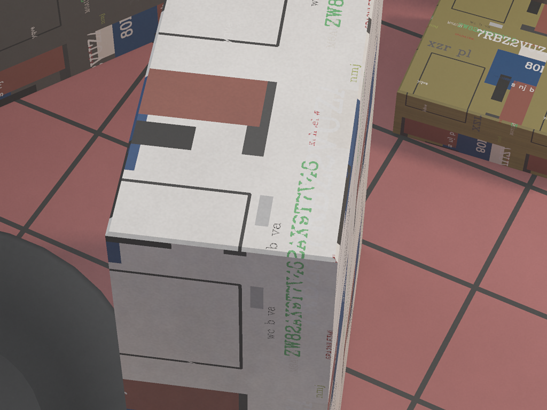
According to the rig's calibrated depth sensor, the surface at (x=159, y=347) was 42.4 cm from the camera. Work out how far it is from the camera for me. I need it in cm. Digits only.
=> 42.4
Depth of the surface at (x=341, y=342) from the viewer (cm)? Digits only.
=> 50.8
